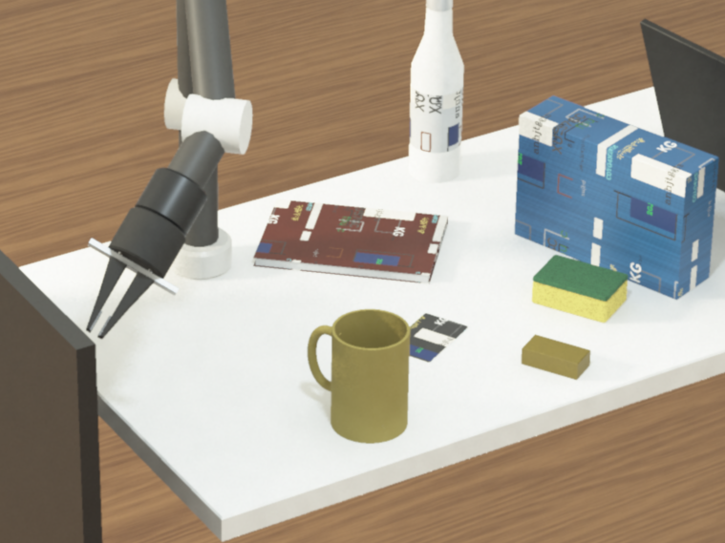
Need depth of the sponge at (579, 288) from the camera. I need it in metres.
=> That's 3.5 meters.
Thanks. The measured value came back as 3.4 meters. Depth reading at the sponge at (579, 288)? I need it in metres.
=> That's 3.4 meters.
